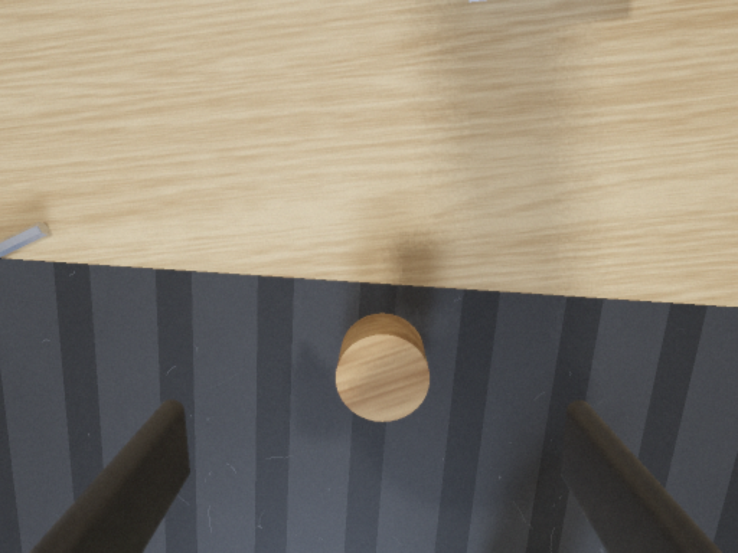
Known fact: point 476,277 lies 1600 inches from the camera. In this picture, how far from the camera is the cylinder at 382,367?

about 7.5 inches

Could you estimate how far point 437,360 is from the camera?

about 8.6 inches

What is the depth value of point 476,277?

It looks closer to 8.3 inches, so I'd double-check that 1600 inches.

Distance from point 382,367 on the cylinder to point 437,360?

about 1.5 inches

